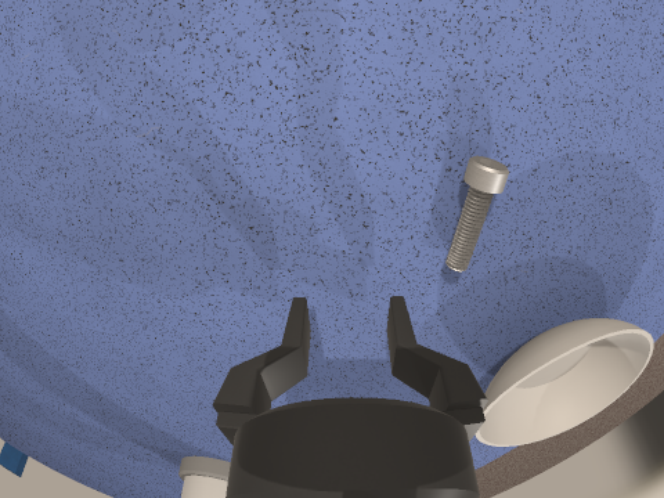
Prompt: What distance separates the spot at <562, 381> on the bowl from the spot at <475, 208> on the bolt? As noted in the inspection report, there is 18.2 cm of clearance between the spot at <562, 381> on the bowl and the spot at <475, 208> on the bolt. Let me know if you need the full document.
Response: 18.2 cm

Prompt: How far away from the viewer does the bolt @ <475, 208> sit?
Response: approximately 11.7 cm

